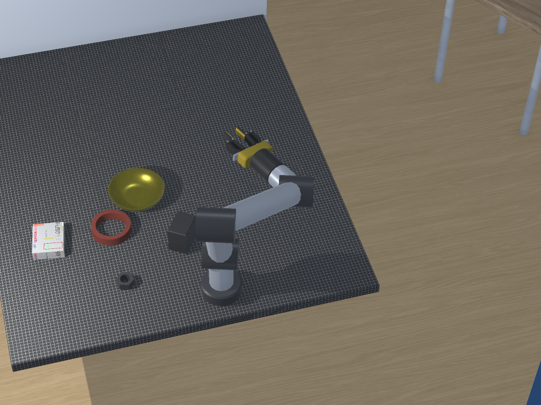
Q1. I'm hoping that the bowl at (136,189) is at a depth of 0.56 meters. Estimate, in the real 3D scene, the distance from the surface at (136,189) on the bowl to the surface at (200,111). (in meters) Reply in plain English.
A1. Going straight from the surface at (136,189) on the bowl to the surface at (200,111) covers 0.33 meters.

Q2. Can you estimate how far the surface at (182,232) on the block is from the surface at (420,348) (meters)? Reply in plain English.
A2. The Euclidean distance from the surface at (182,232) on the block to the surface at (420,348) measures 0.97 meters.

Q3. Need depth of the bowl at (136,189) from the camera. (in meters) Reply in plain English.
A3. The distance from the camera to the bowl at (136,189) is 3.08 meters.

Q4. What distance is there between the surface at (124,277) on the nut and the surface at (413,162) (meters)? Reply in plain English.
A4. Going straight from the surface at (124,277) on the nut to the surface at (413,162) covers 1.45 meters.

